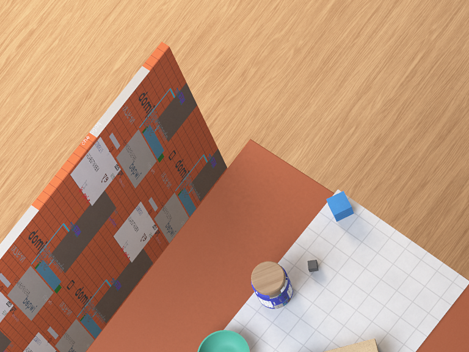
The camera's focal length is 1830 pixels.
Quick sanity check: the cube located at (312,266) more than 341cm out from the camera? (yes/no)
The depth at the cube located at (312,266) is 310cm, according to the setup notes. No
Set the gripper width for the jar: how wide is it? Roughly 6cm
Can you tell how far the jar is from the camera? Roughly 303cm
